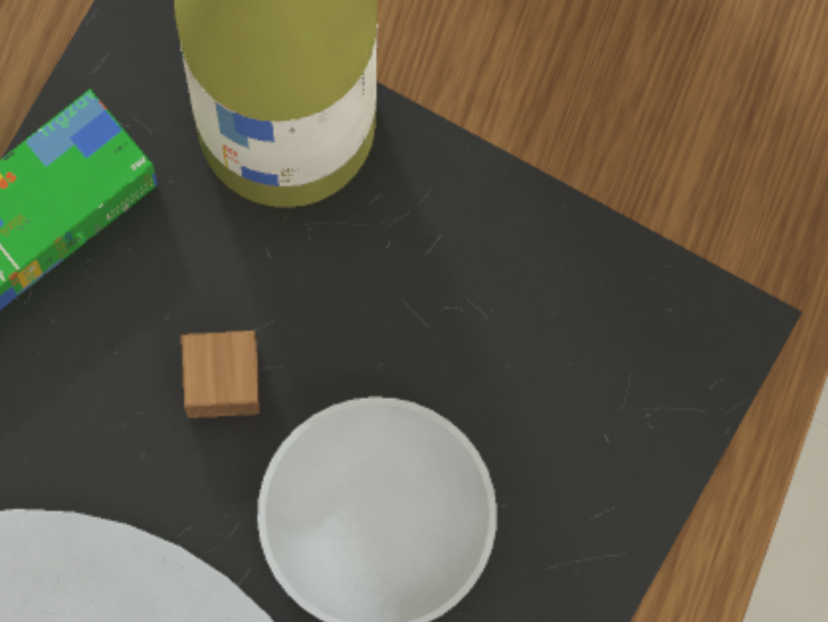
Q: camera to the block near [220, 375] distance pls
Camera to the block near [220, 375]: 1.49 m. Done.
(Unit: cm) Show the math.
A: Distance ≈ 149.0 cm (your figure)
No estimate is needed, so the answer is 149.0 cm.
